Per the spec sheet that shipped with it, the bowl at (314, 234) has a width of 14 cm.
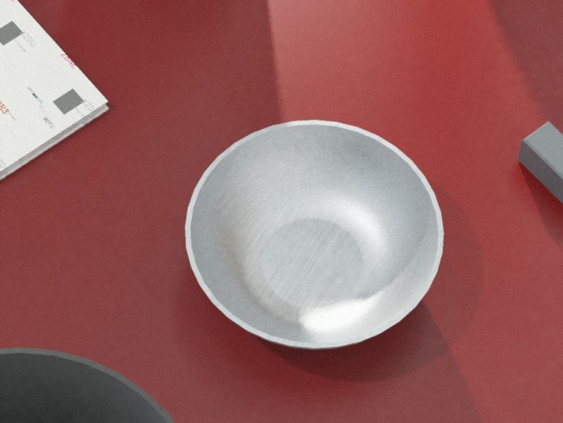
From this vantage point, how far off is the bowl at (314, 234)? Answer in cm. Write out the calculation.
True span = 14.0 cm (as stated)
Endpoints: (185, 241), (443, 228)
Span in pixels = sqrt((443 - 185)^2 + (241 - 228)^2) = 258 px
Focal length ≈ 1700 px
Depth = focal length * true span / span in pixels = 1700 * 14.0 / 258 = 92.2 cm
